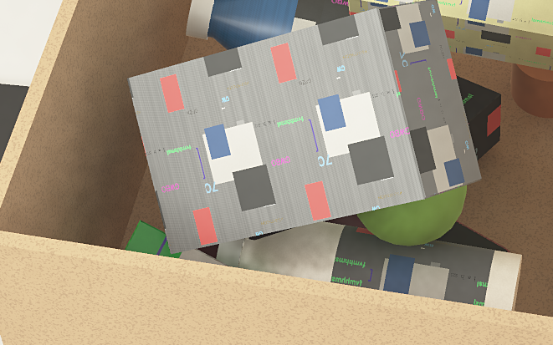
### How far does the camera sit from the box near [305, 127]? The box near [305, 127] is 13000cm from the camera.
That 13000cm doesn't fit this picture. I'd estimate 102.5cm.

